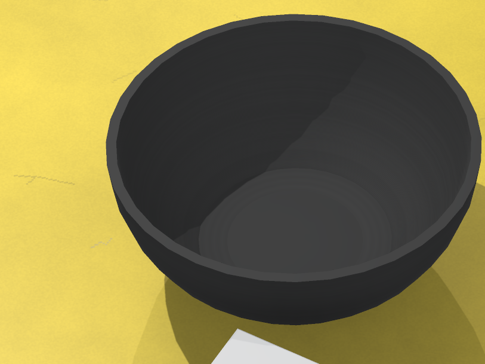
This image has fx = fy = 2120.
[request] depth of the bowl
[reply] Approx. 66 cm.
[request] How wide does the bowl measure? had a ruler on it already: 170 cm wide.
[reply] About 10.7 cm, going by the photo. Is 170 cm a typo?
